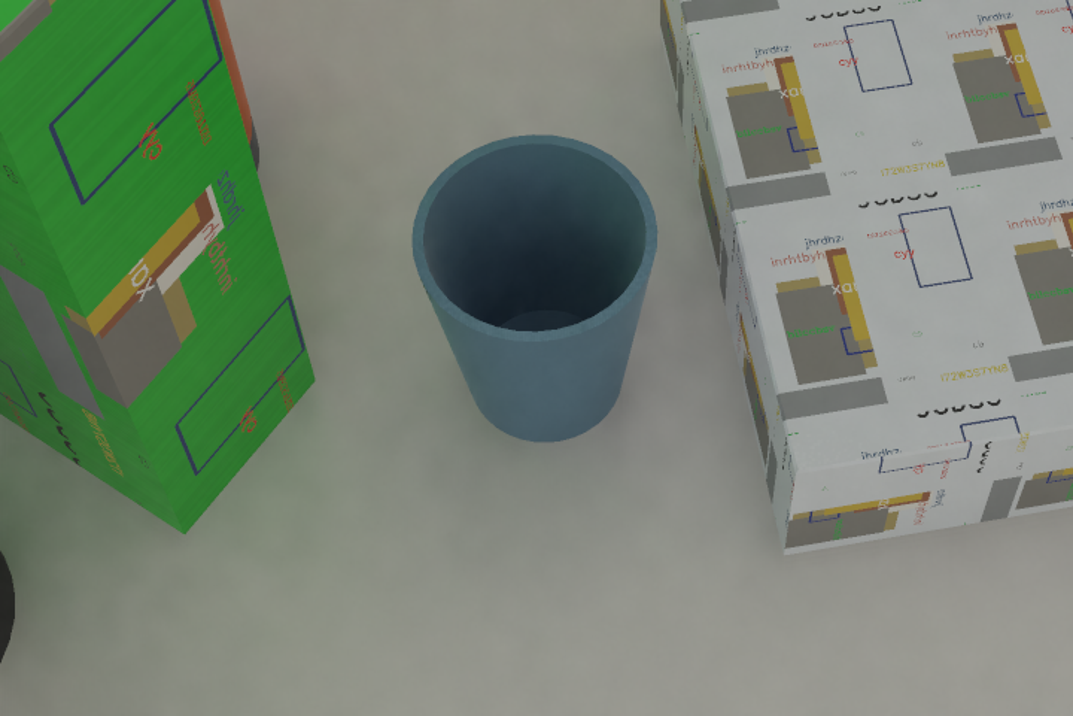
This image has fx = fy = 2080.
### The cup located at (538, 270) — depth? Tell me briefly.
61.1cm, roughly.

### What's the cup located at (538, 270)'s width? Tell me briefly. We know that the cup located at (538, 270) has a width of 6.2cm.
6.2cm wide.

